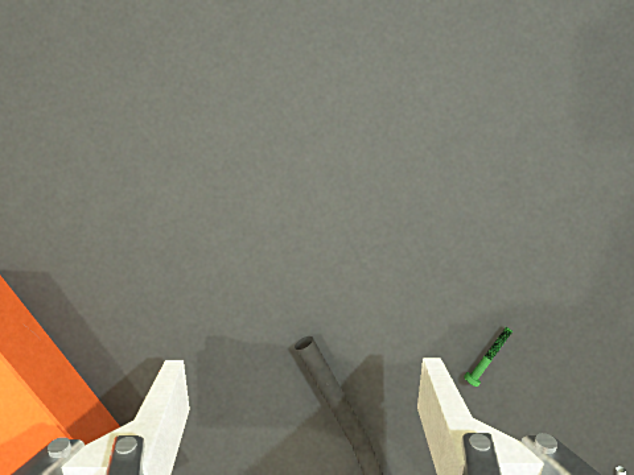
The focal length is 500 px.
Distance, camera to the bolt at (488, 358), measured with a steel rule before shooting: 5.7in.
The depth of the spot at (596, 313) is 5.9in.
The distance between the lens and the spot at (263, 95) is 4.7in.
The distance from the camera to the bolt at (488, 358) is 5.7in.
